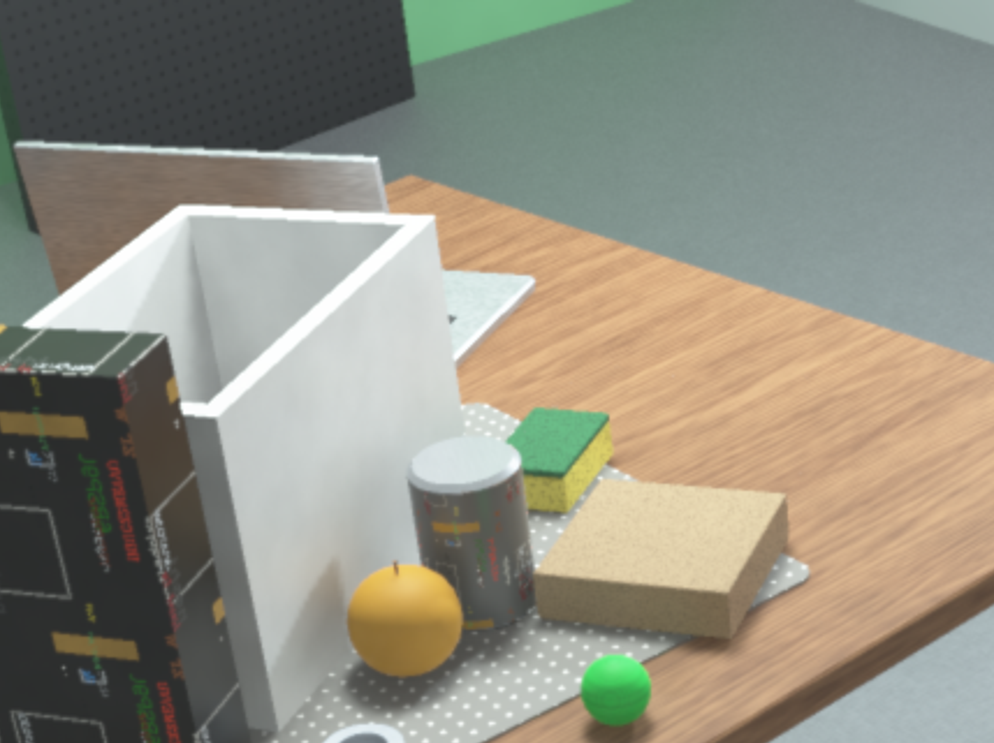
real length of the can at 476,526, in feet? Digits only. 0.4
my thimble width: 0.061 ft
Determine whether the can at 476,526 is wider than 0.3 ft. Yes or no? No.
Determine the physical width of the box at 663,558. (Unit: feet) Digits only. 0.5
